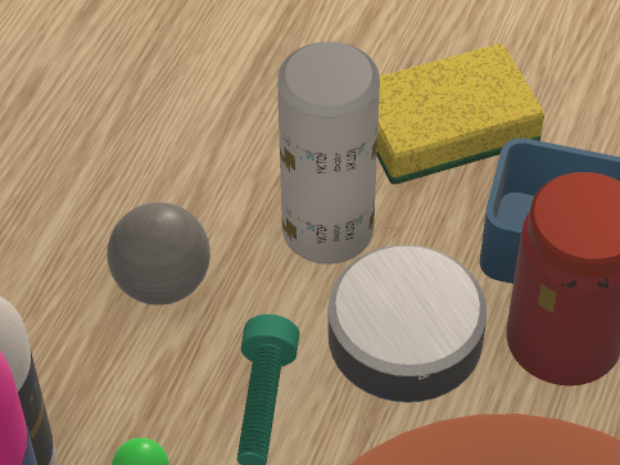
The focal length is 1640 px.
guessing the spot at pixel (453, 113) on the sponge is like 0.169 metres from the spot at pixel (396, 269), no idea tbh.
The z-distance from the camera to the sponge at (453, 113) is 0.971 metres.
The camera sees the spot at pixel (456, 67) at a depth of 0.994 metres.
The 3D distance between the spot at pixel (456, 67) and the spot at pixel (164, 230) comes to 0.223 metres.
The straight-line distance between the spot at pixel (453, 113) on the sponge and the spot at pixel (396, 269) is 0.125 metres.
